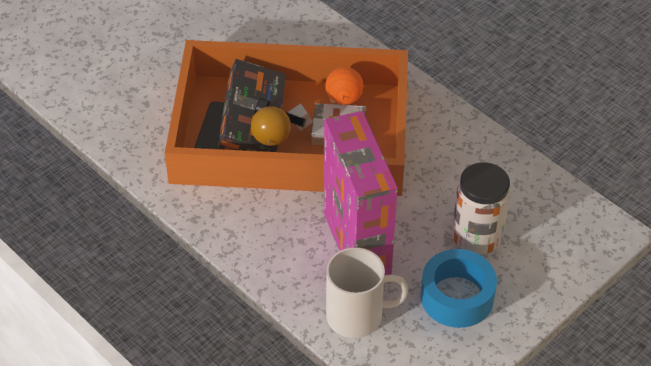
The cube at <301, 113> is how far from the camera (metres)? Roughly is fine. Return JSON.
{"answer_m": 2.2}
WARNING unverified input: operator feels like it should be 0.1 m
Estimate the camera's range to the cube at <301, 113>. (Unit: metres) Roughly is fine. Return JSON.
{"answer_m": 2.2}
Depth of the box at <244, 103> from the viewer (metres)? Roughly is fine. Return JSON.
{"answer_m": 2.2}
